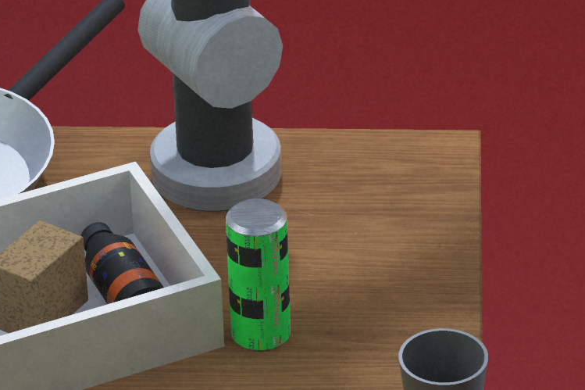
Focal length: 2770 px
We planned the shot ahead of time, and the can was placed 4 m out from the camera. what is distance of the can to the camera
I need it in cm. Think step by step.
Depth = 400.0 cm (as stated)
No estimate is needed, so the answer is 400.0 cm.
